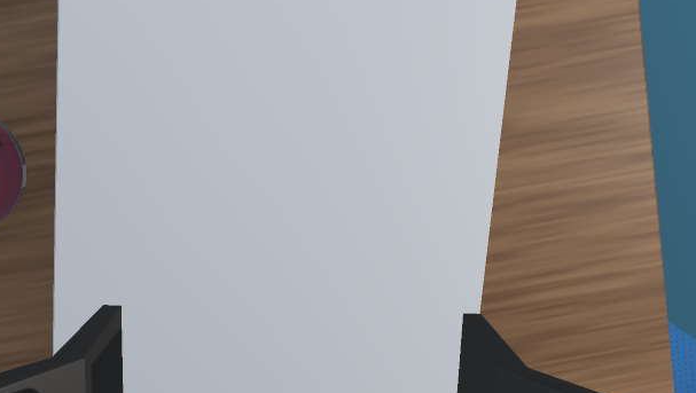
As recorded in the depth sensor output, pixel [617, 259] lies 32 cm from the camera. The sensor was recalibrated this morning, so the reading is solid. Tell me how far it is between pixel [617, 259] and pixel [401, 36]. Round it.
Around 17 cm
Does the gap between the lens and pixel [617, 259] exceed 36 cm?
No
